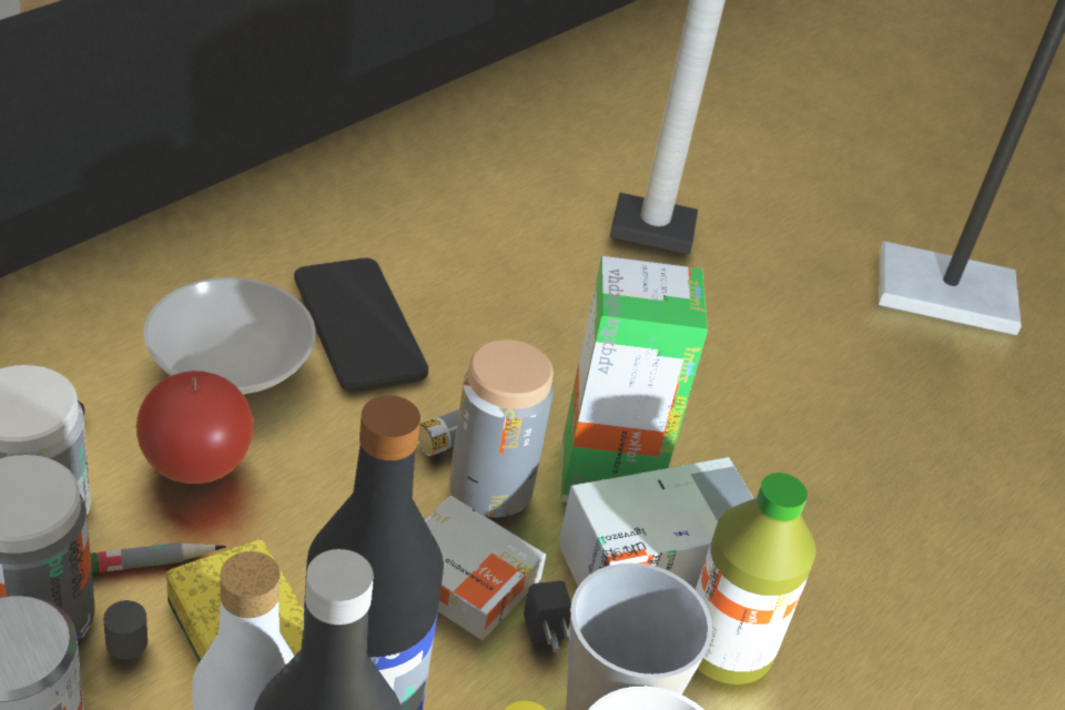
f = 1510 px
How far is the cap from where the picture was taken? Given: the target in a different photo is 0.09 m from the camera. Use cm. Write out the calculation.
Physical size ≈ 2.6 cm
Endpoints: (104, 629), (146, 629)
Size in the image = 146 − 104 = 42 px
Distance from the camera = focal length × physical size ÷ size in the image = 1510 × 2.6 ÷ 42 = 93.5 cm
